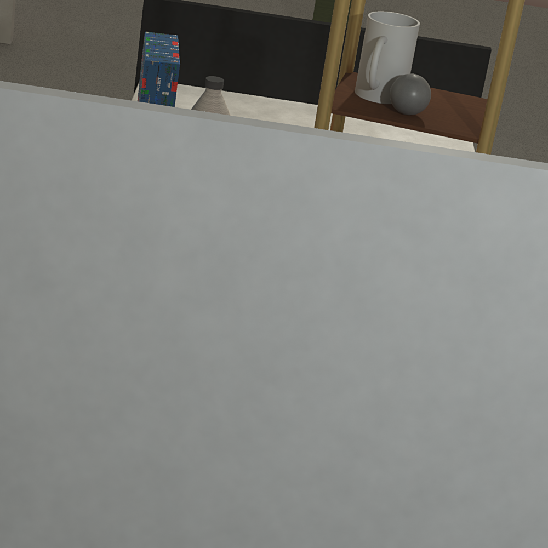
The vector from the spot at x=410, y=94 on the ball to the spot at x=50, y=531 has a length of 0.78 m.
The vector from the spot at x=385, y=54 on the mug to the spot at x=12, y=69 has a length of 2.93 m.
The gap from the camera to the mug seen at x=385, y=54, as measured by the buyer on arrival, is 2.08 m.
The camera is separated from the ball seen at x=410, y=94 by 2.04 m.
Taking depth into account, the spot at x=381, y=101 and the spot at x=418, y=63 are 0.91 m apart.
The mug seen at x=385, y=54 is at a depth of 2.08 m.
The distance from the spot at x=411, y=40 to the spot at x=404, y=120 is 0.12 m.
